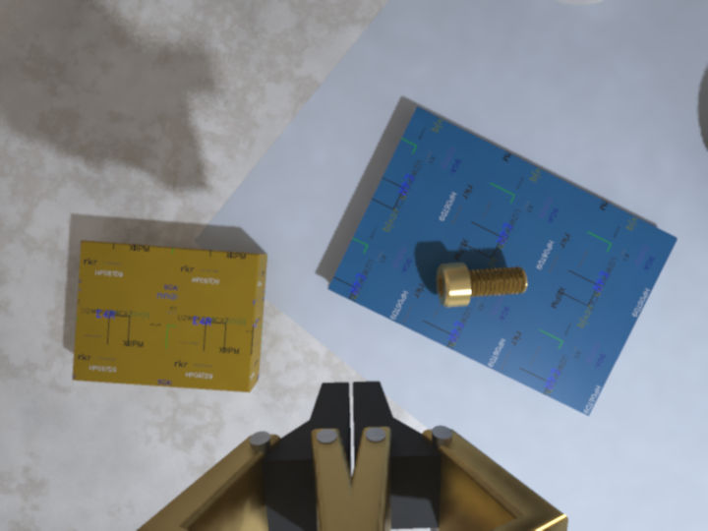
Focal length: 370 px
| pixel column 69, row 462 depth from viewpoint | 0.235 metres. |
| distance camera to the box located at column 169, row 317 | 0.211 metres. |
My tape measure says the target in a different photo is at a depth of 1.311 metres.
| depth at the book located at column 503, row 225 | 0.224 metres. |
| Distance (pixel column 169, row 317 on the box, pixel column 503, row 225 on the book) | 0.202 metres. |
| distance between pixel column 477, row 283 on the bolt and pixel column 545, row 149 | 0.104 metres. |
